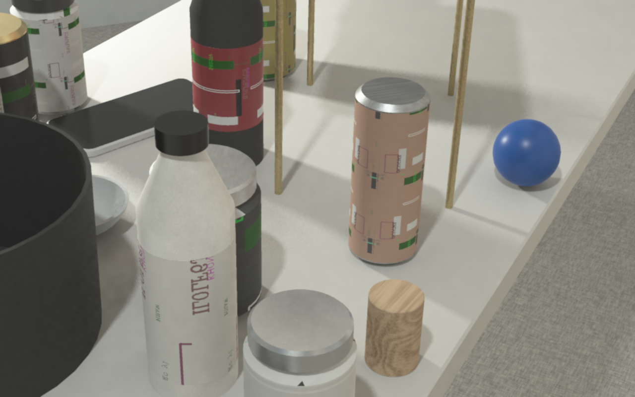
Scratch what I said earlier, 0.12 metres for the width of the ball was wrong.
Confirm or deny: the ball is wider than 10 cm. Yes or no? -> no
